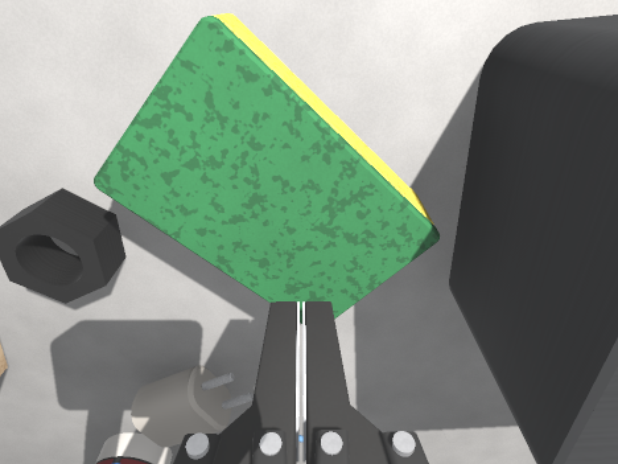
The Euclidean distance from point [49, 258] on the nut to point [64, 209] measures 1.2 inches.
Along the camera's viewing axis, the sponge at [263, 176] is 4.5 inches out.
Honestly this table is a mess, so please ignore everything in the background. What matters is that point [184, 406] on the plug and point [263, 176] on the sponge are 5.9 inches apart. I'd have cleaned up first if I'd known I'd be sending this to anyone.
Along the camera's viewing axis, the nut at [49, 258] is 6.8 inches out.
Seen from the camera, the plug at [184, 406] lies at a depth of 8 inches.
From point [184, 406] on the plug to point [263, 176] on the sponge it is 5.9 inches.
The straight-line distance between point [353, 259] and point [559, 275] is 2.6 inches.
